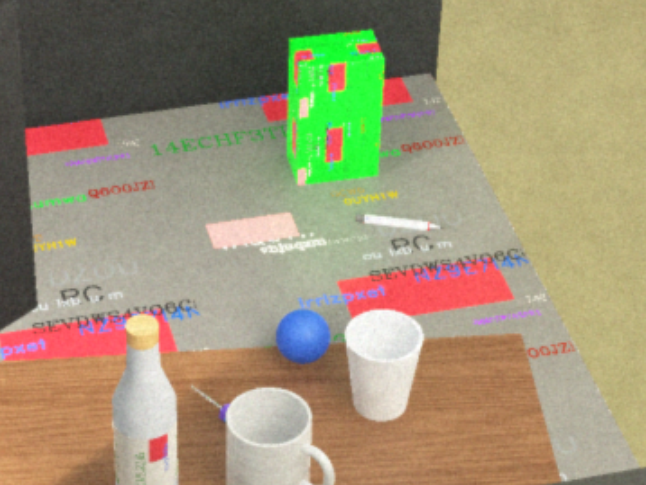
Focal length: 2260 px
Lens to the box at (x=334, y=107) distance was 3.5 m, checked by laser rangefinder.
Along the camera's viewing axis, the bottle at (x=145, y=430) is 2.9 m out.
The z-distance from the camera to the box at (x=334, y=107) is 3.5 m.
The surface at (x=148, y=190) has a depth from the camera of 3.6 m.
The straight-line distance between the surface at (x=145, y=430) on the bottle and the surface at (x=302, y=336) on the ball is 0.4 m.
